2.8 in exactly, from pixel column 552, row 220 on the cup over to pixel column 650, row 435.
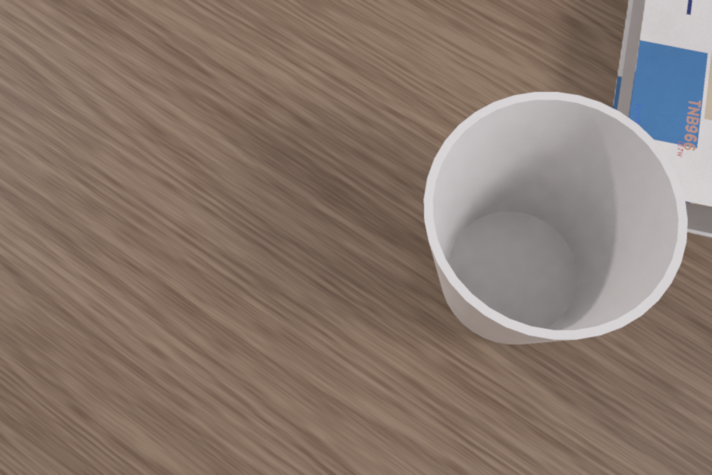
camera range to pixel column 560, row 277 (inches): 9.9
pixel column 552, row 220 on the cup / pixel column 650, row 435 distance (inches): 2.8
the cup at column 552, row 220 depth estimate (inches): 10
